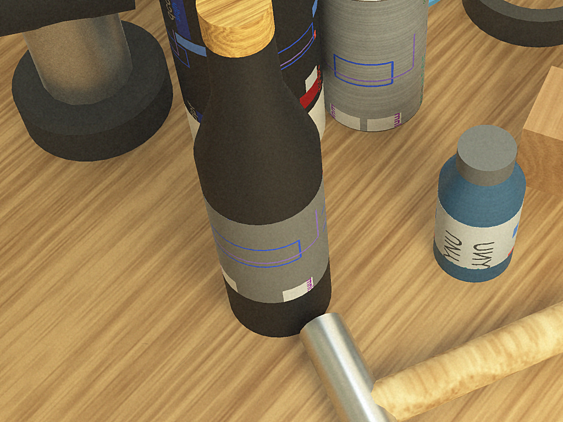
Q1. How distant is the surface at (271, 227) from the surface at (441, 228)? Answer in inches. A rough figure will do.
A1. 5 inches

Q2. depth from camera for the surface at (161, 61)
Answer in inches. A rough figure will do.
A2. 26 inches

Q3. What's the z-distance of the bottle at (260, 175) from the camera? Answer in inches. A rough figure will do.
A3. 18 inches

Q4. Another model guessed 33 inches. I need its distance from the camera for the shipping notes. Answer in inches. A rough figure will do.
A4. 18 inches

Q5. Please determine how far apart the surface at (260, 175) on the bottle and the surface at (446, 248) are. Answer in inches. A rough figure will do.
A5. 6 inches

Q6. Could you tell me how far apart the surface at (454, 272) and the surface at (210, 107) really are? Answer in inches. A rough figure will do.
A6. 8 inches

